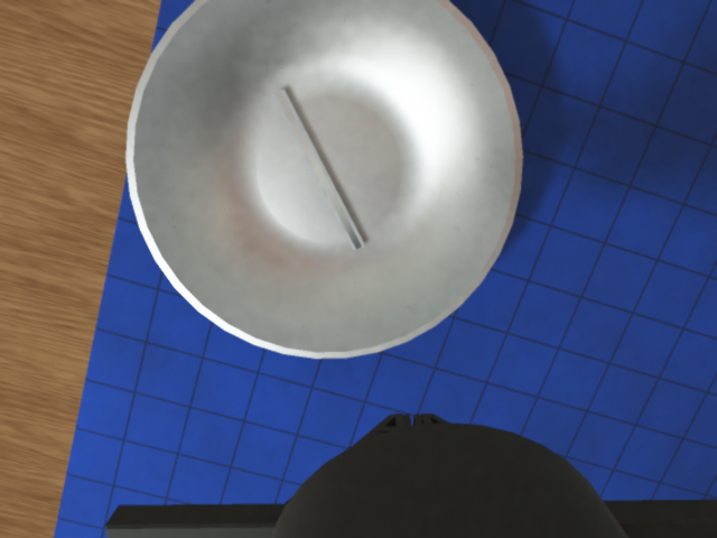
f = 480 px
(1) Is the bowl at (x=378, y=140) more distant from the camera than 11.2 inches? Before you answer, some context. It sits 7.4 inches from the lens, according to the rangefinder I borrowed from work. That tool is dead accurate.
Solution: nope
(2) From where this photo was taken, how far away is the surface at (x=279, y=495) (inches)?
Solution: about 9 inches
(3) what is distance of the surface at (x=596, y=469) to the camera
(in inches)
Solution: about 9 inches
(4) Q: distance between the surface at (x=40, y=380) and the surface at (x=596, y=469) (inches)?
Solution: about 40.1 inches
